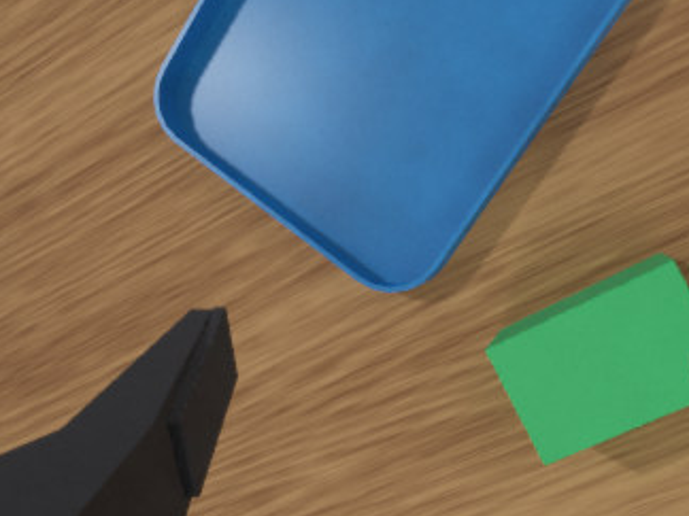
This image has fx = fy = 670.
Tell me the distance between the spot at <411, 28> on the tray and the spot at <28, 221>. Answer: Approx. 23.4 cm.
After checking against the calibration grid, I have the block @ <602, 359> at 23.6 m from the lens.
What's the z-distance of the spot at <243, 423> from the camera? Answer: Approx. 34.6 cm.
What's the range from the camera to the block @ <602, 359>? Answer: That 23.6 m doesn't fit this picture. I'd estimate 23.6 cm.
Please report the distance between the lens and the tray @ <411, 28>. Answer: Approx. 30.1 cm.
